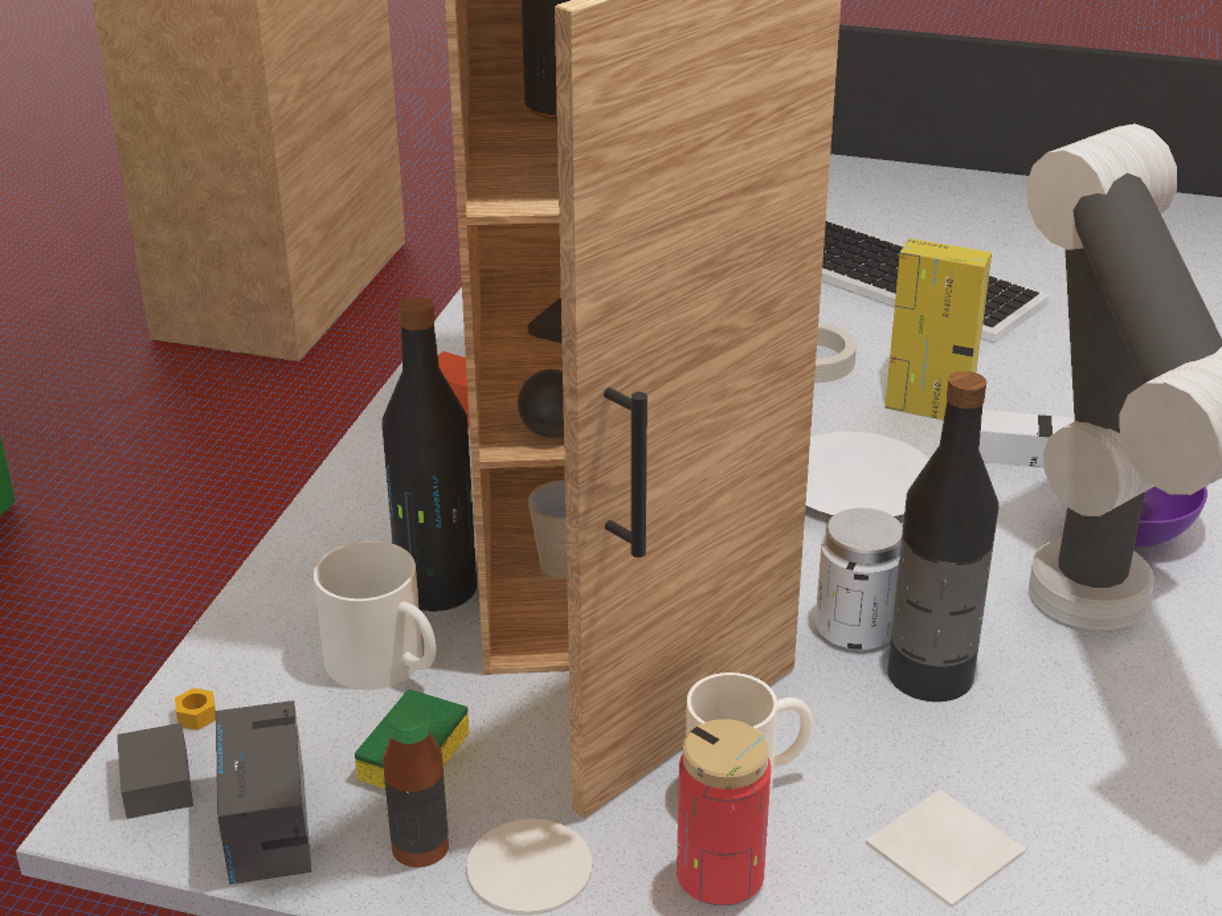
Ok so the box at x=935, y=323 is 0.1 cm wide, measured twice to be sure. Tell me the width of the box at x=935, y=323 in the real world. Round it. 0.1 cm can't be right. It looks like about 0.1 meters.
